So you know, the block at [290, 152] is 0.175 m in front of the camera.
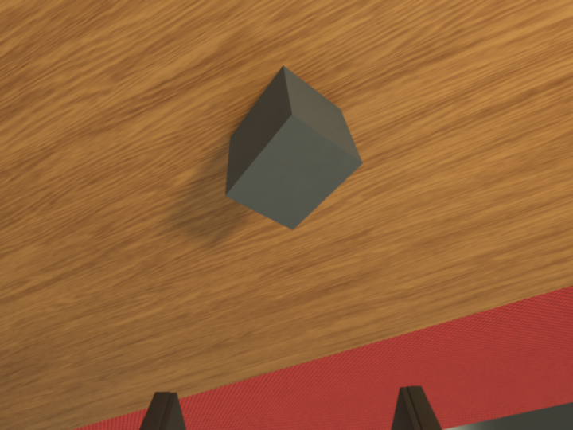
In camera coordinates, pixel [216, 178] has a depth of 0.258 m.
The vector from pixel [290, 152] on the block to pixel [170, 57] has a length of 0.092 m.
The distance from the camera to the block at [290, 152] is 0.175 m.
